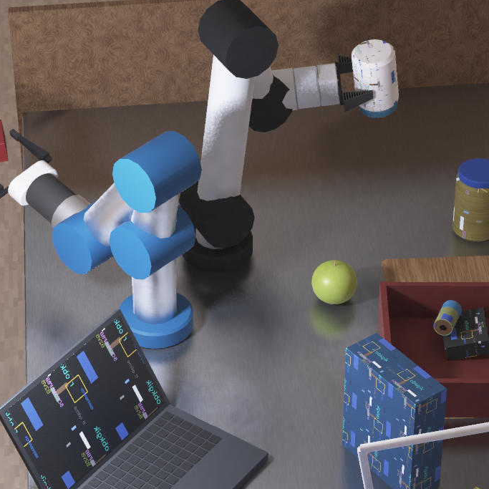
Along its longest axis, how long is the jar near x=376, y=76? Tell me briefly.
It's 0.14 metres long.
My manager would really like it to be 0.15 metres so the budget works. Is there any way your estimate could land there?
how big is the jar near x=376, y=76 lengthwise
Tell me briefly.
0.14 metres, roughly.
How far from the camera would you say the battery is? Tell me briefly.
It's about 3.16 metres away.
